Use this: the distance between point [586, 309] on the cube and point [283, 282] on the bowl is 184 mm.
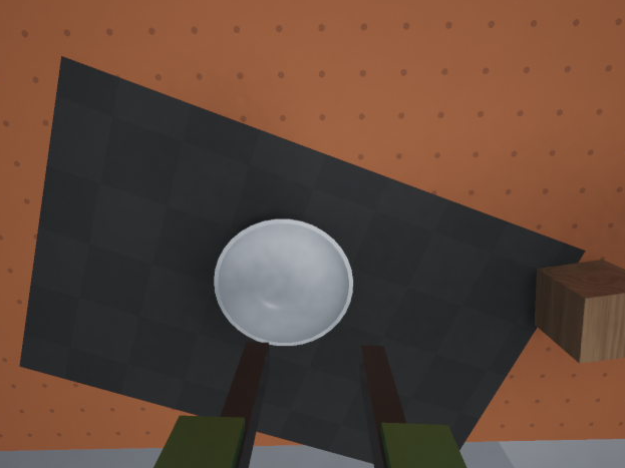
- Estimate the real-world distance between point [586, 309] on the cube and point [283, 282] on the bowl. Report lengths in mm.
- 184 mm
